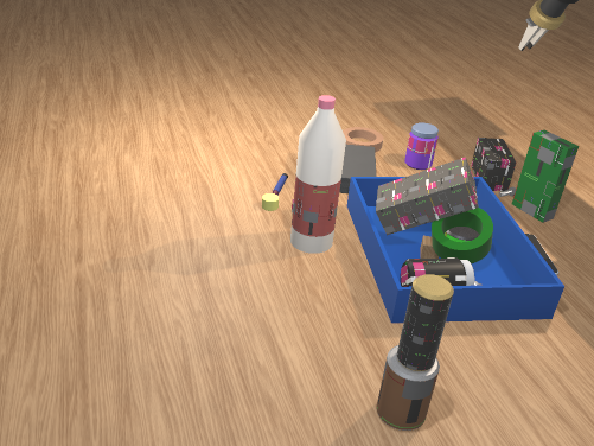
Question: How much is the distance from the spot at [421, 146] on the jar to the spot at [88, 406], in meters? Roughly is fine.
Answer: 1.03 m

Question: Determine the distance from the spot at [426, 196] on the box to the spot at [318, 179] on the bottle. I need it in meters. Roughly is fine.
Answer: 0.21 m

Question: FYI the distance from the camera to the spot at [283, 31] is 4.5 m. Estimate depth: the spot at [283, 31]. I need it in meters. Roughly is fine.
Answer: 4.5 m

